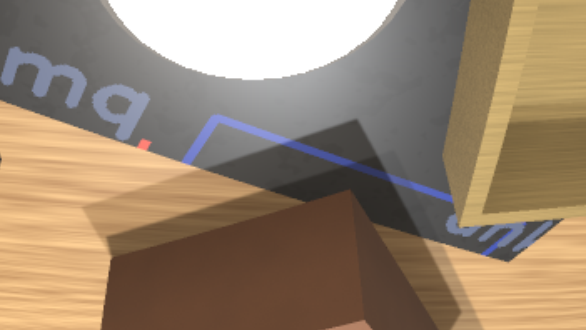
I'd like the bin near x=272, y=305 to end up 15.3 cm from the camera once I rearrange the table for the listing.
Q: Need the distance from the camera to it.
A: 26.5 cm
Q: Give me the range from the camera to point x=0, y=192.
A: 28.1 cm
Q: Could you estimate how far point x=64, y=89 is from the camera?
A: 23.5 cm
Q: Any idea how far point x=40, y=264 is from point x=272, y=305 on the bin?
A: 13.2 cm
